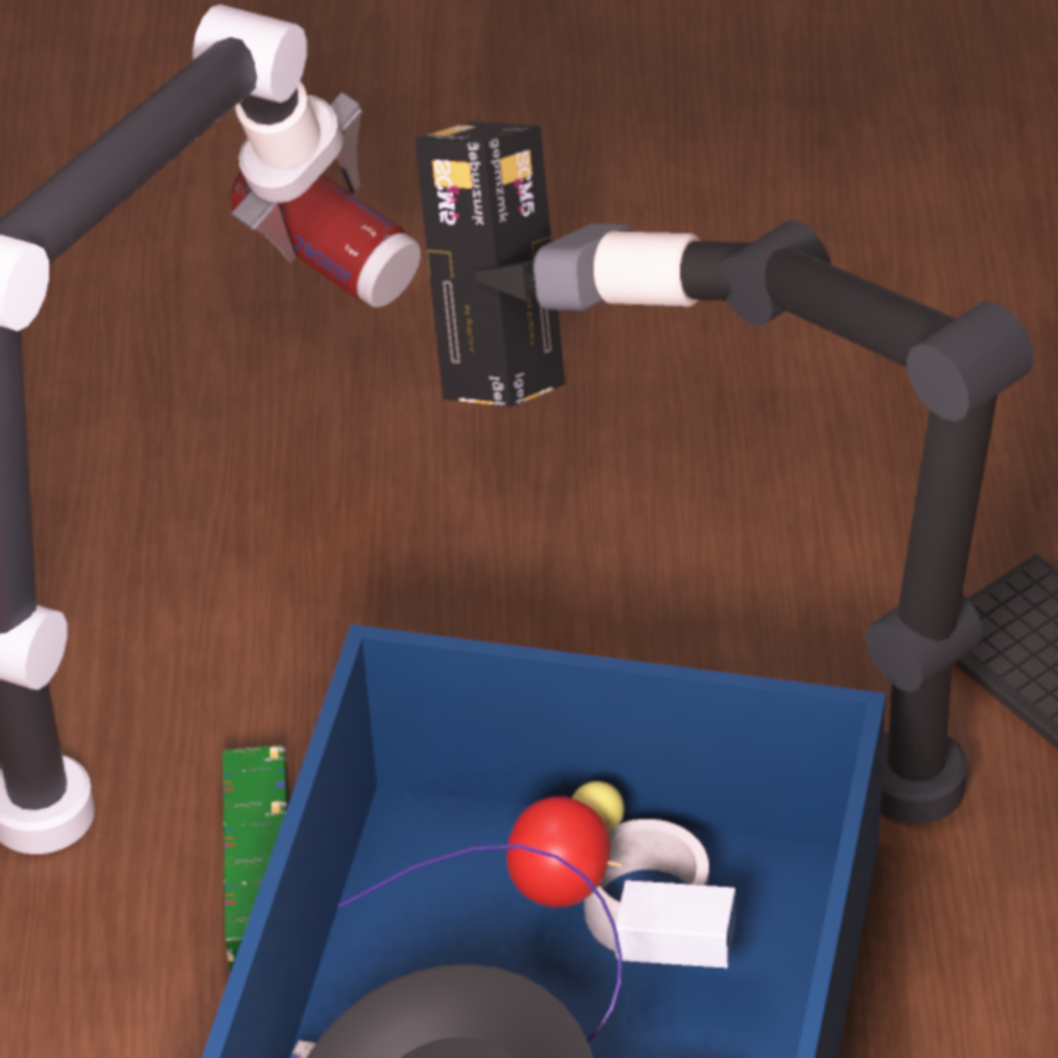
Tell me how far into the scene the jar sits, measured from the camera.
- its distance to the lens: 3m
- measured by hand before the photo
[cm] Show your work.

Distance ≈ 300.0 cm (your figure)
No estimate is needed, so the answer is 300.0 cm.
